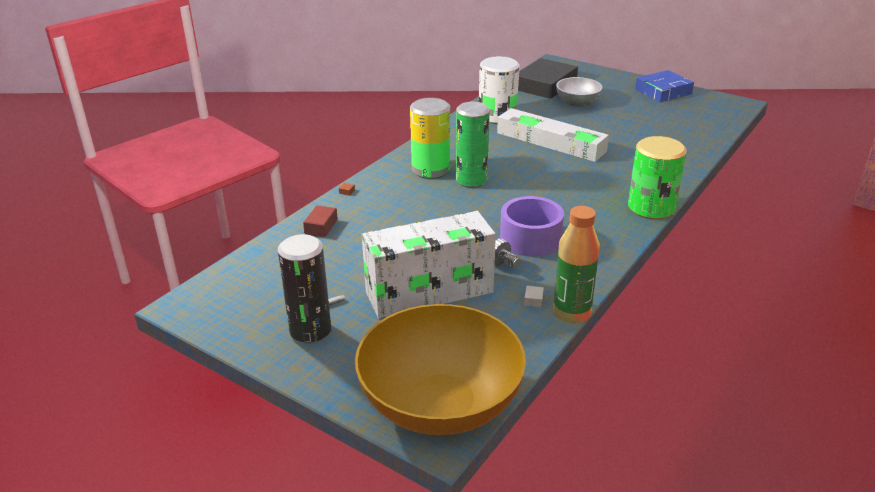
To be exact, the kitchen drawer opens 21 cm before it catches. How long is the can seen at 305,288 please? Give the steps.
Depth ≈ 97.1 cm
Opposite edges: (298, 235), (313, 342)
Span in the image = sqrt((313 - 298)^2 + (342 - 235)^2) = 108 px
Focal length ≈ 800 px
Physical span = depth * span in the image / focal length = 97.1 * 108 / 800 = 13.1 cm
